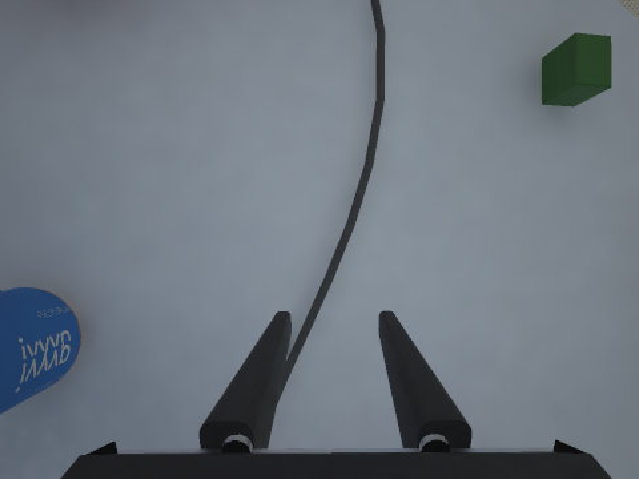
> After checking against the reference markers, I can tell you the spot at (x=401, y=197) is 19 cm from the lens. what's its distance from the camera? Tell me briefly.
19 cm from the camera.
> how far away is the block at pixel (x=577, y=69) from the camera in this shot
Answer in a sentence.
That's 17.2 cm.
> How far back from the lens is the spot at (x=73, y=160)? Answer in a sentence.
That's 17.8 cm.
